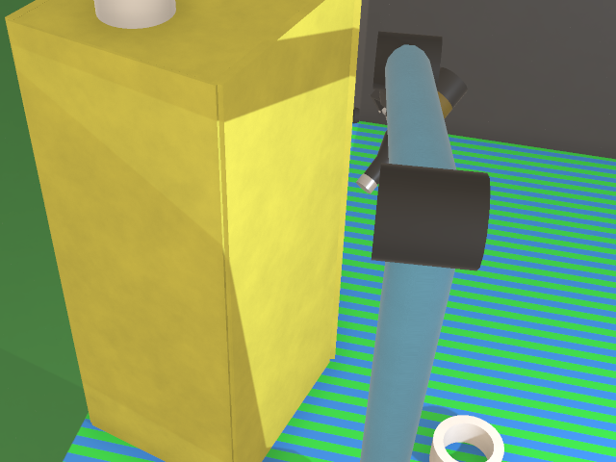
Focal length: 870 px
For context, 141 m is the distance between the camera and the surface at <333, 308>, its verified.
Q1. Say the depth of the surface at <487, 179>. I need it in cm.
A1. 65.2 centimetres

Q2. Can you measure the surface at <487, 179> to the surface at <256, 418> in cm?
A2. 69.6 centimetres

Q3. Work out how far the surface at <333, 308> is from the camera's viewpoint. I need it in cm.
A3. Roughly 141 centimetres. The 141 m figure must have the wrong number or unit.

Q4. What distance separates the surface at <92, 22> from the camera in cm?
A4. 92.5 centimetres

